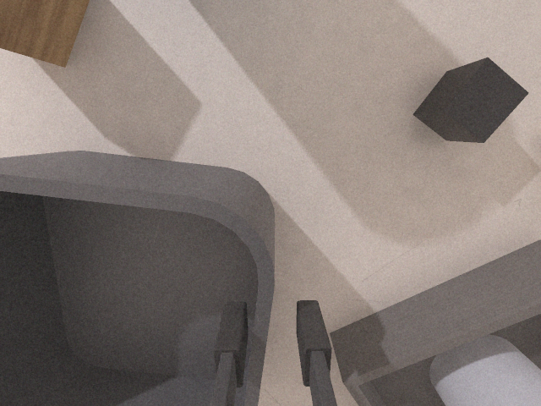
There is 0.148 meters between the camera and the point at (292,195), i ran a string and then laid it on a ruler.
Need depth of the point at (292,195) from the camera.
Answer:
0.148 meters.
